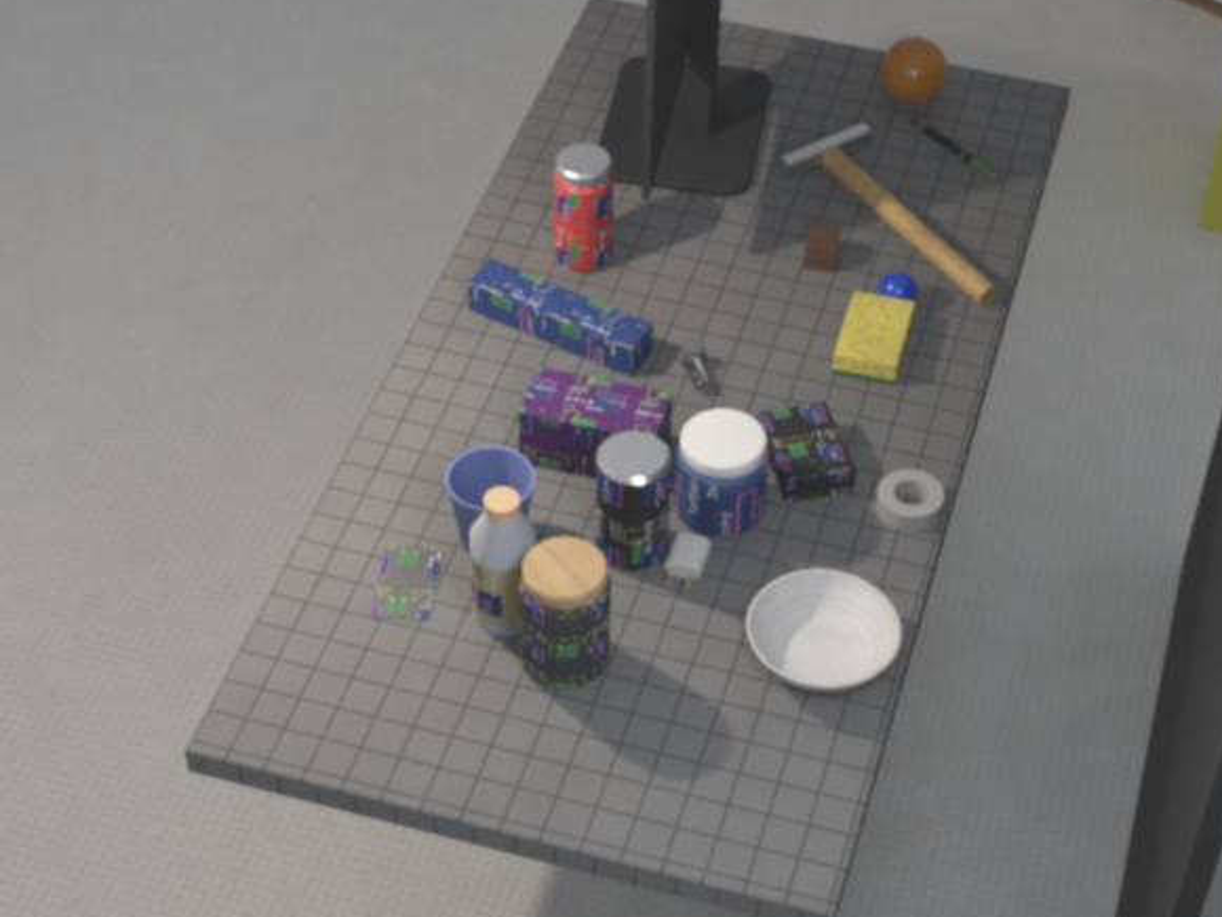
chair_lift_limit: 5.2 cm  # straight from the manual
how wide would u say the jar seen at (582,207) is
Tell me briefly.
Somewhere near 6 cm.
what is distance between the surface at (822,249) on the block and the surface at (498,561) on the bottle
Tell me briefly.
Approximately 59 cm.
